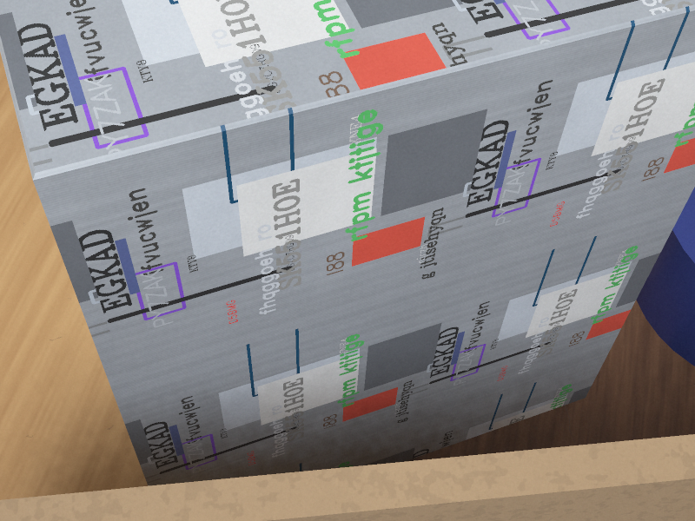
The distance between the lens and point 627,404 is 36.5 centimeters.
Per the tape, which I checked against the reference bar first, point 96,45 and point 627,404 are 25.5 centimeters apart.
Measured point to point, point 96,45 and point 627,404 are 25.5 centimeters apart.
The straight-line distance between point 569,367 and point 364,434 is 7.7 centimeters.
